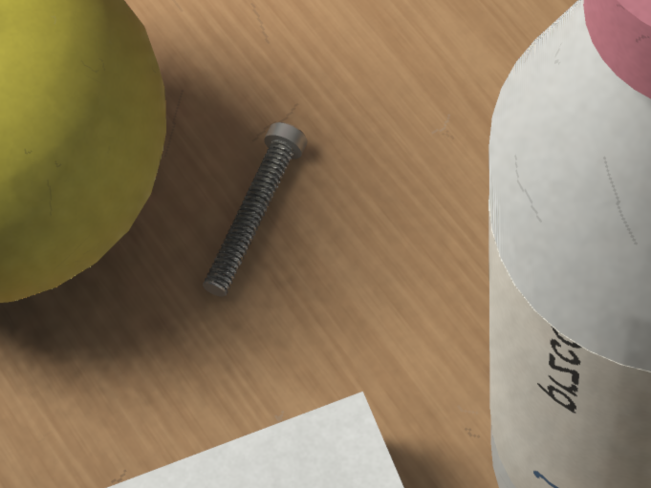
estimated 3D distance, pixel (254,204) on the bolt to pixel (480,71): 5.4 centimetres
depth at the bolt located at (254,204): 34.9 centimetres
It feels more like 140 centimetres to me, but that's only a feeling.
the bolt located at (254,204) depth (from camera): 34.9 centimetres
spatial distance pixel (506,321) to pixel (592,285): 3.5 centimetres
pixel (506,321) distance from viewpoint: 26.2 centimetres
